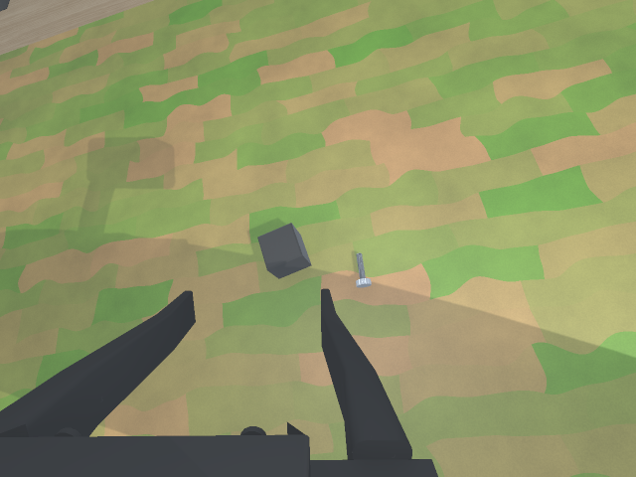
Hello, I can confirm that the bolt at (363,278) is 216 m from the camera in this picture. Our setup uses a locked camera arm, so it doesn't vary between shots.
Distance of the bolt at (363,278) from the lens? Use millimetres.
It looks closer to 216 mm, so I'd double-check that 216 m.
